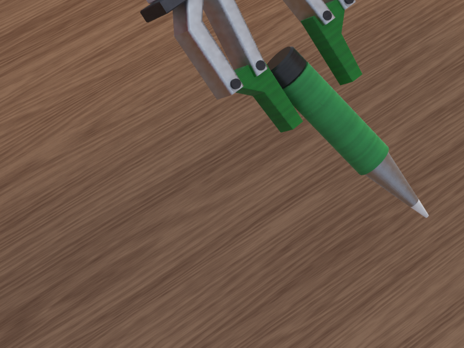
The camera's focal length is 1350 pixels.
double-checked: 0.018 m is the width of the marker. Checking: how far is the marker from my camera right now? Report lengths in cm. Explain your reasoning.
Actual size: about 1.8 cm, as given
Edge pixels: (336, 150), (365, 123)
Size in the image = sqrt((365 - 336)^2 + (150 - 123)^2) = 40 px
Distance = focal length * actual size / size in the image = 1350 * 1.8 / 40 = 60.8 cm
